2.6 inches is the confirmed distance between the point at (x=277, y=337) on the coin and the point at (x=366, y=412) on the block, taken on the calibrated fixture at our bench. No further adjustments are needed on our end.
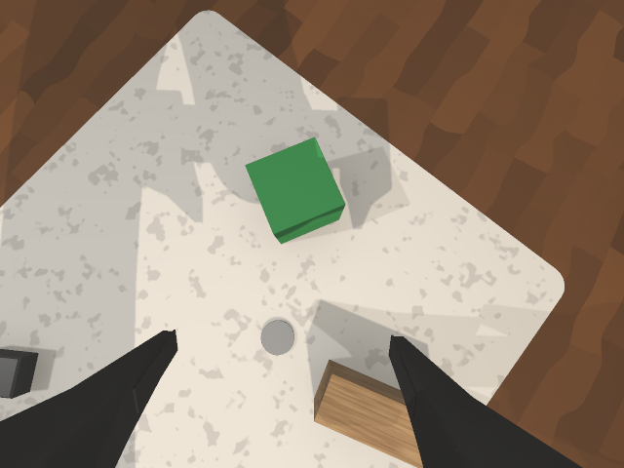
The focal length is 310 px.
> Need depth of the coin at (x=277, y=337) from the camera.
That's 7.6 inches.
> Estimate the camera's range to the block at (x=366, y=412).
It's 6.3 inches away.
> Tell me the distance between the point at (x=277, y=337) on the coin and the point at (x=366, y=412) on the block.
The stated value is 2.6 inches.
